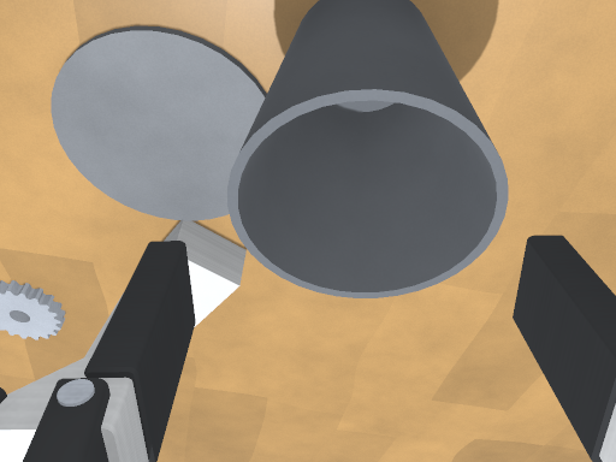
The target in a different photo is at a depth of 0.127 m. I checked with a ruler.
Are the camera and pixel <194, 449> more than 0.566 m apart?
No.

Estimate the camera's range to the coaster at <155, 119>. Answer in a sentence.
The coaster at <155, 119> has a depth from the camera of 0.248 m.

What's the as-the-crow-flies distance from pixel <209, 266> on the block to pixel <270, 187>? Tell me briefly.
Straight-line distance, pixel <209, 266> on the block to pixel <270, 187>: 0.11 m.

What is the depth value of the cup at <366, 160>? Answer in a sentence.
Relative to the camera, the cup at <366, 160> sits at a depth of 0.222 m.

